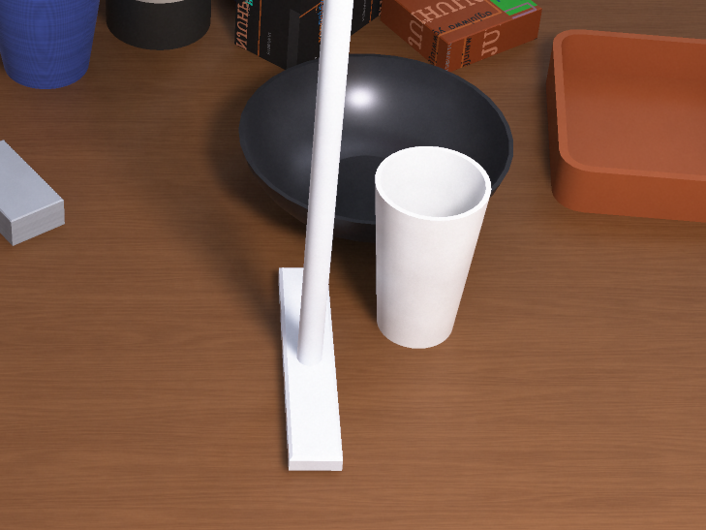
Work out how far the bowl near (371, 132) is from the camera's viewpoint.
129.3 cm.
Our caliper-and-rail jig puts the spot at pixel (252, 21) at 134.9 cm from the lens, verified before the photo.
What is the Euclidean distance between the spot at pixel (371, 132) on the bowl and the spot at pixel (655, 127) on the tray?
19.9 cm.
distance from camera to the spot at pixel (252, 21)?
134.9 cm.
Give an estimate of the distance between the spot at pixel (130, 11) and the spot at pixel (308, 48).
12.8 cm.
